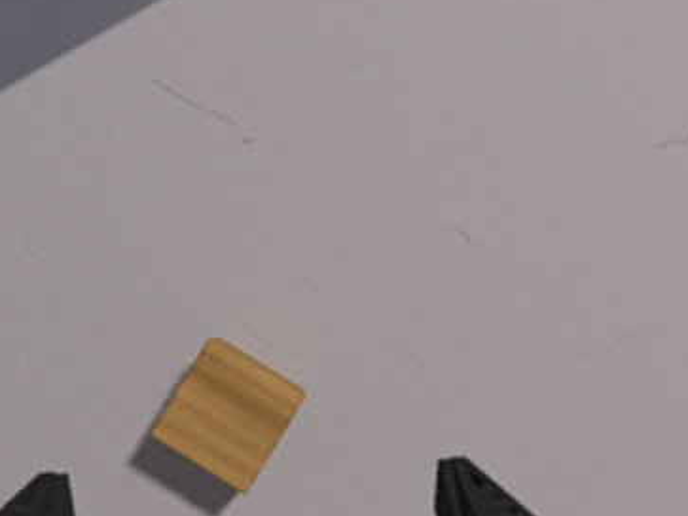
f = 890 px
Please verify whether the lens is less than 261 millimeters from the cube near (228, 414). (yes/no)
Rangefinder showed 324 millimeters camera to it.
No
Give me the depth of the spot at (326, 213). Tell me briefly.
The depth at the spot at (326, 213) is 374 millimeters.
